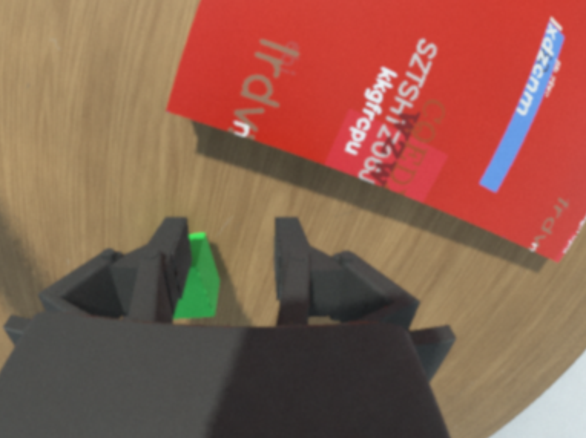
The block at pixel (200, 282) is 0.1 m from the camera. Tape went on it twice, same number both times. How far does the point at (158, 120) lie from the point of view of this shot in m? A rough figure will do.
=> 0.09
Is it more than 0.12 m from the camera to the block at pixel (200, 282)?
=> No
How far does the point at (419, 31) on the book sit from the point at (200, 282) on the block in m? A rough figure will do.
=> 0.1
